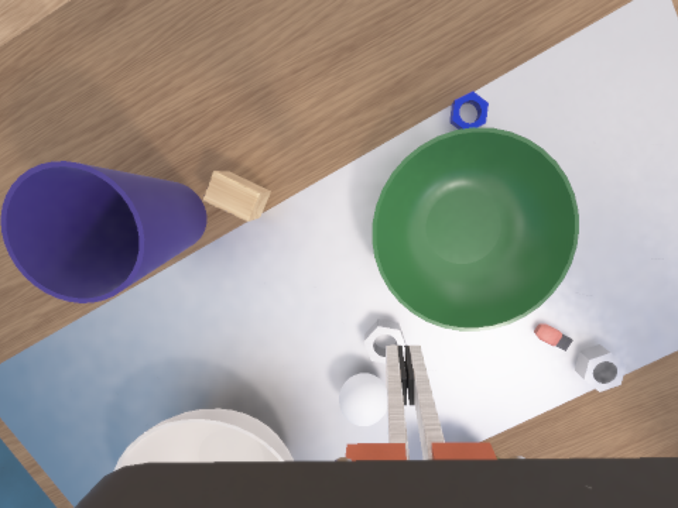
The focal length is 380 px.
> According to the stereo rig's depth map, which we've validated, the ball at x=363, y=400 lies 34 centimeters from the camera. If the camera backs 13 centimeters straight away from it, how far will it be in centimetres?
47 centimeters.
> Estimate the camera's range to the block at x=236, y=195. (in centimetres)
32.6 centimeters.
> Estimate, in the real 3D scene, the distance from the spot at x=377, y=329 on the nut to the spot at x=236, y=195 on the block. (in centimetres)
17.1 centimeters.
